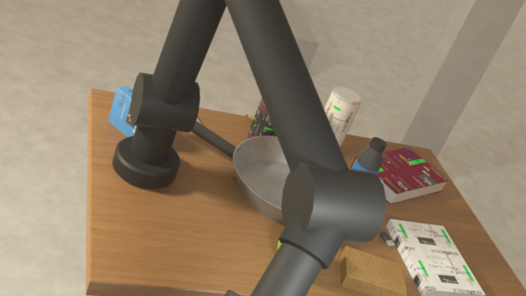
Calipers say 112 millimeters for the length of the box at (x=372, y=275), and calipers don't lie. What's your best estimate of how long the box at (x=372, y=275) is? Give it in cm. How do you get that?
True size = 11.2 cm (your figure)
No estimate is needed, so the answer is 11.2 cm.
